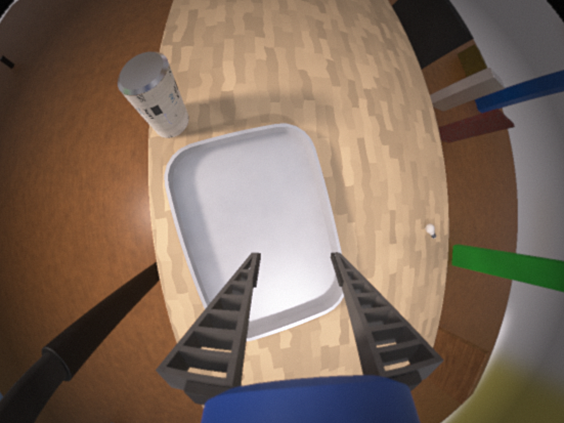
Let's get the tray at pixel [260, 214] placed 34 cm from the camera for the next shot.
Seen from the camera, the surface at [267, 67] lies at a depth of 30.2 cm.
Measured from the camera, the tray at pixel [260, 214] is 29.6 cm away.
